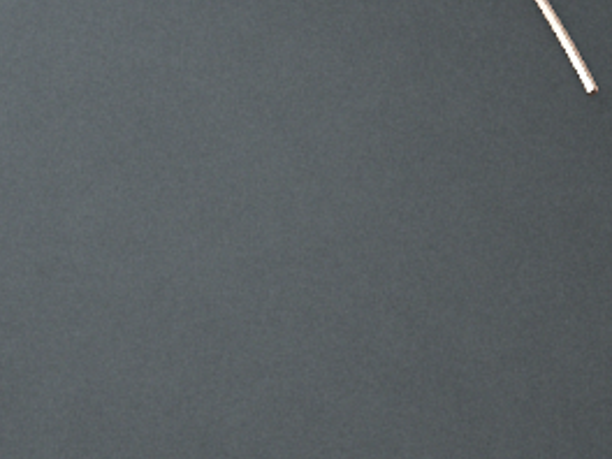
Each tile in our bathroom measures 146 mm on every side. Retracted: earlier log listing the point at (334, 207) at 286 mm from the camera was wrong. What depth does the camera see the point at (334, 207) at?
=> 171 mm.
